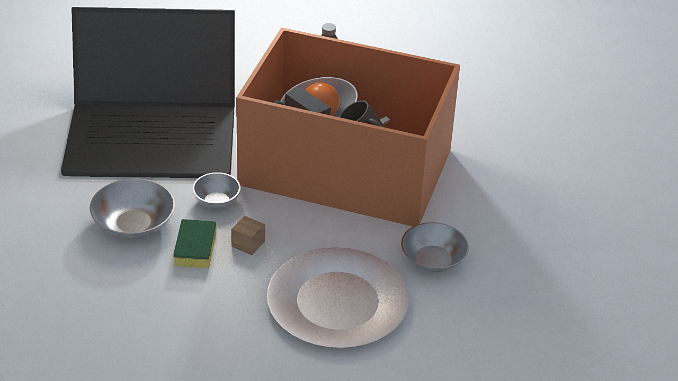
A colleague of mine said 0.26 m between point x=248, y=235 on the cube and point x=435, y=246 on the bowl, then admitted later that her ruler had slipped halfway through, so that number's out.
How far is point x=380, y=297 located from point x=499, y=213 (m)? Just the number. 0.35
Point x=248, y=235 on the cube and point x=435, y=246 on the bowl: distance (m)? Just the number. 0.36
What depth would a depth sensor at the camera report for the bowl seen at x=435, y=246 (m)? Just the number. 2.63
